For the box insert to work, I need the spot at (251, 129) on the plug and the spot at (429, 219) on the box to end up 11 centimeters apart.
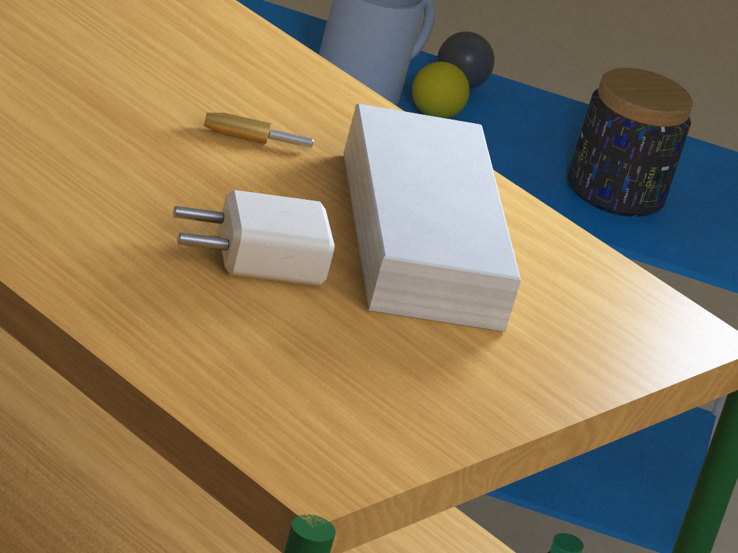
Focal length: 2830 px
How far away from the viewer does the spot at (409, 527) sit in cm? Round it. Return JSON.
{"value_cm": 118}
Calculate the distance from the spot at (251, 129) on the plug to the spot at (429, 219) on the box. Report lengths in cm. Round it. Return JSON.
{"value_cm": 10}
